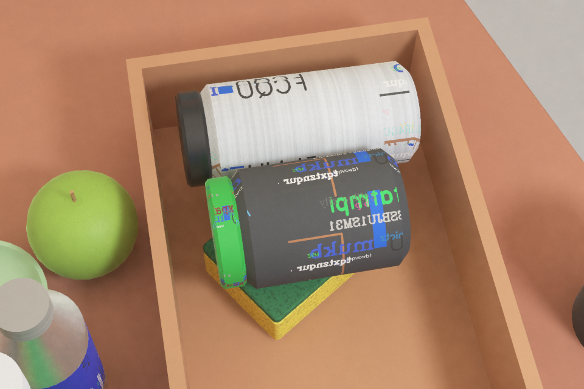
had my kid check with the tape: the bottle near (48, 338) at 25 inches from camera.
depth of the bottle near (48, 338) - 25 inches.
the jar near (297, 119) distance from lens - 29 inches.
